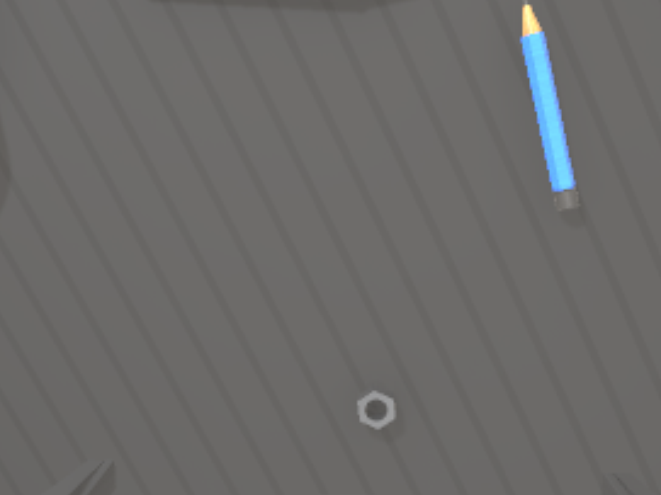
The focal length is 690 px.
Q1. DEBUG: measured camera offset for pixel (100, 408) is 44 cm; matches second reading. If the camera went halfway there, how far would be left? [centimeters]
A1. 22

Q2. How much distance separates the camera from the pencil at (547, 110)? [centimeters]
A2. 37.3

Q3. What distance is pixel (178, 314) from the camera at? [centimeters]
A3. 42.5

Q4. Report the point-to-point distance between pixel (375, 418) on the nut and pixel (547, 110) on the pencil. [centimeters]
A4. 20.4

